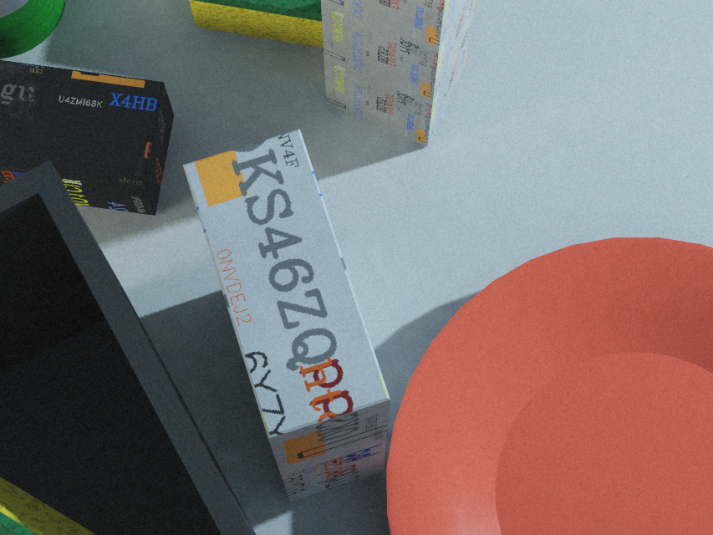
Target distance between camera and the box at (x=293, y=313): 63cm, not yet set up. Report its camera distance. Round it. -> 51cm.
